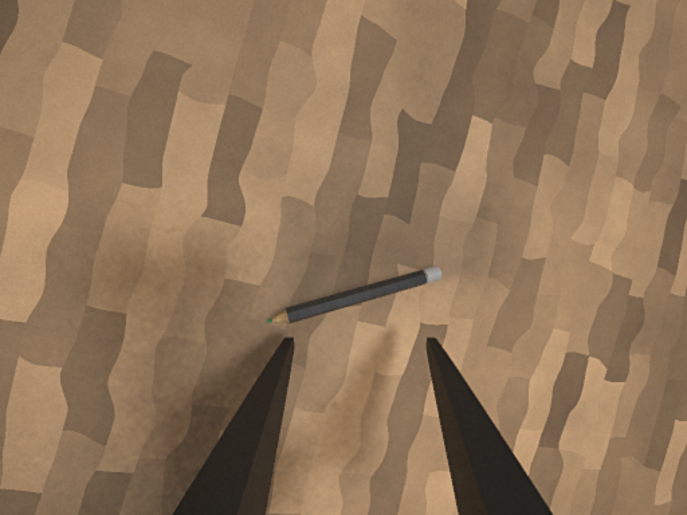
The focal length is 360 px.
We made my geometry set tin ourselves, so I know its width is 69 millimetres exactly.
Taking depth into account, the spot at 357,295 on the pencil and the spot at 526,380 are 134 millimetres apart.
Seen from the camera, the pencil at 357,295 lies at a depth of 195 millimetres.
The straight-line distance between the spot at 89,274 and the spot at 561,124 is 280 millimetres.
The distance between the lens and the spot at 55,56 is 162 millimetres.
